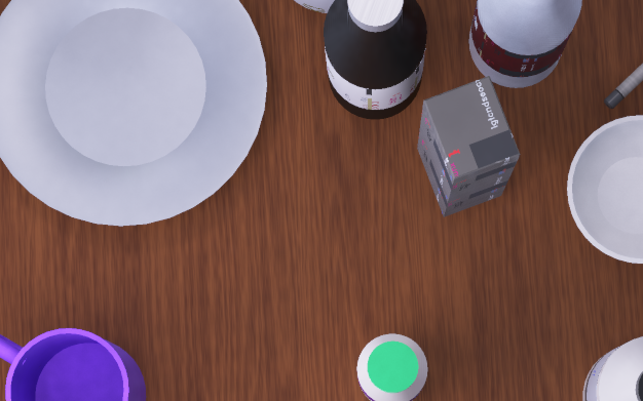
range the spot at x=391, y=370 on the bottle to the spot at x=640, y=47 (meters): 0.28
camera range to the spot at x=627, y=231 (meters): 1.44
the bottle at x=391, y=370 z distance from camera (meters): 1.34
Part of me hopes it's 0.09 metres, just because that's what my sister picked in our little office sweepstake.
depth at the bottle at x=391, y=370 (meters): 1.34
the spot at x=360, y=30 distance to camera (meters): 1.26
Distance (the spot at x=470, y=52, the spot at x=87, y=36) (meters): 0.24
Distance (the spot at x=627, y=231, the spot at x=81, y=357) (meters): 0.35
